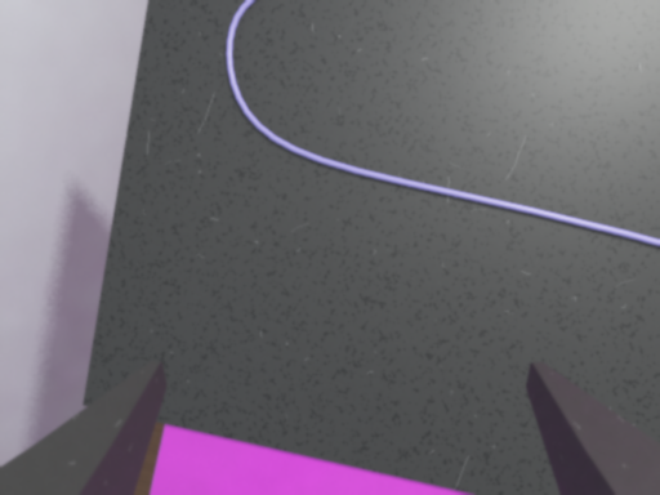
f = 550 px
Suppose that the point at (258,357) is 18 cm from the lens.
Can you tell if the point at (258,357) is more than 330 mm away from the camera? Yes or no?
No

